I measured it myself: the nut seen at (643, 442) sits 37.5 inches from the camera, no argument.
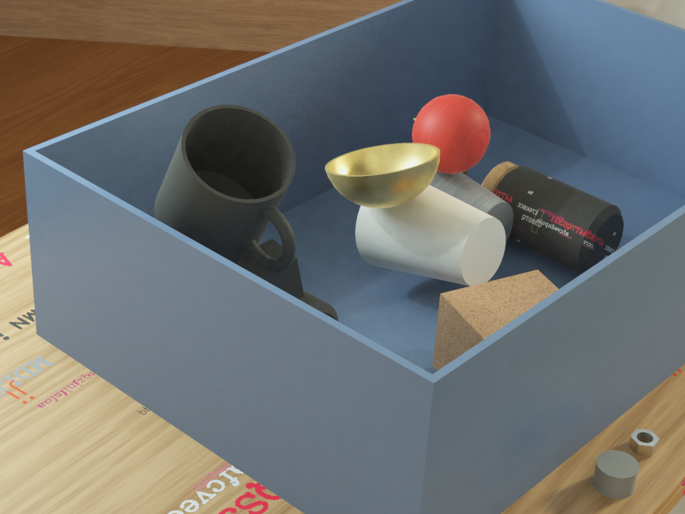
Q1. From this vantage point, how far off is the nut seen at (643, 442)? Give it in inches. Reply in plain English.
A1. The range from the camera to the nut seen at (643, 442) is 37.5 inches.

